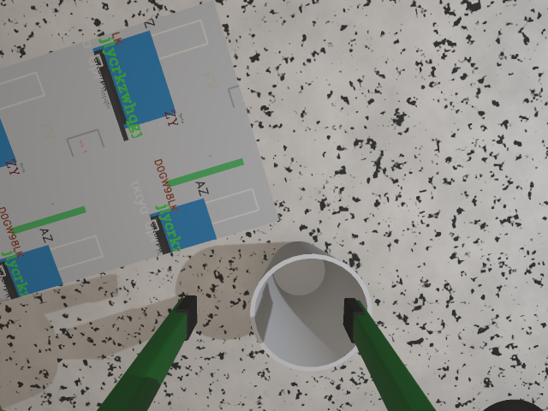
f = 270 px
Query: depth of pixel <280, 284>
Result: roughly 10.5 in
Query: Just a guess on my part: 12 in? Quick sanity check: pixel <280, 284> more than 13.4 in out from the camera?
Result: no
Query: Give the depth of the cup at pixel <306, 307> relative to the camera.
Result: roughly 9.7 in
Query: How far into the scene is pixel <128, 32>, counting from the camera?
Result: roughly 9.8 in
